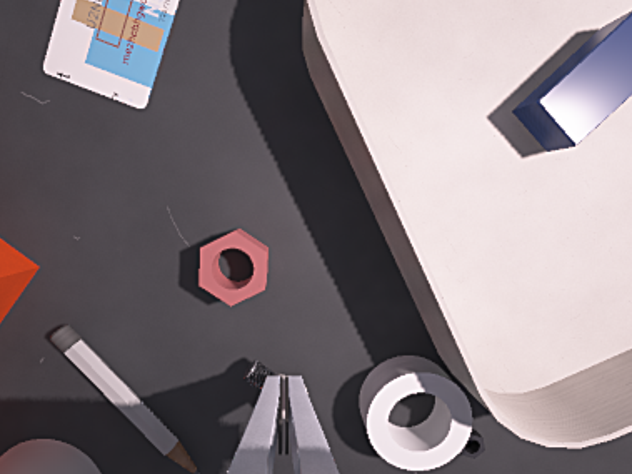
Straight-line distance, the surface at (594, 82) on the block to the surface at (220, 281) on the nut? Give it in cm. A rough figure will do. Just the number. 19
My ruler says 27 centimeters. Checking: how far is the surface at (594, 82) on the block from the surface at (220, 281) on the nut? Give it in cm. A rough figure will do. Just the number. 27
